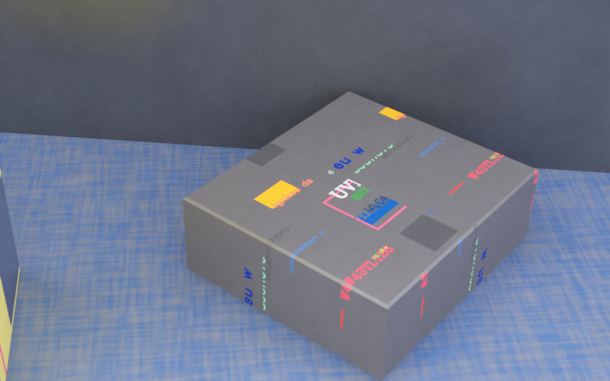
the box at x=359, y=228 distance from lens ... 11.7 inches
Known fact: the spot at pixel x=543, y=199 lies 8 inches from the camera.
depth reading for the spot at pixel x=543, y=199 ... 8 inches
